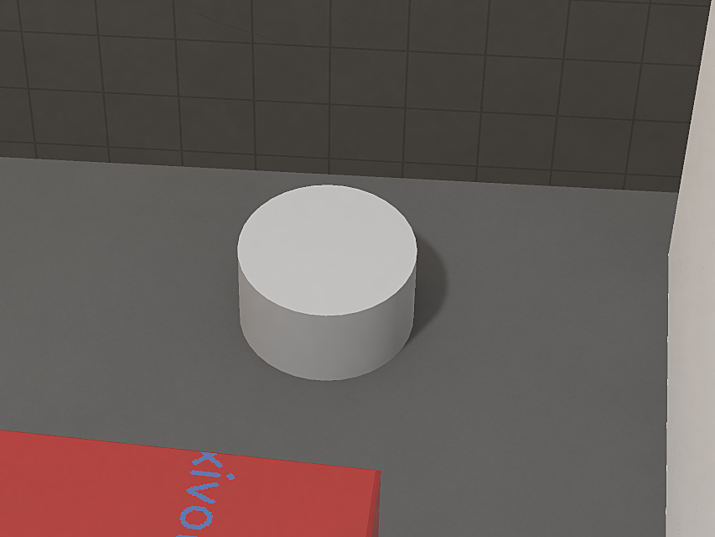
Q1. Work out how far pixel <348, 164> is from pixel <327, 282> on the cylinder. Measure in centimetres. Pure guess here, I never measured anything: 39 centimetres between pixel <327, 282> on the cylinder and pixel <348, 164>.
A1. 54.2 centimetres.

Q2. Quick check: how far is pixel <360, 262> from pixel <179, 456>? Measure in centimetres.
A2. 12.5 centimetres.

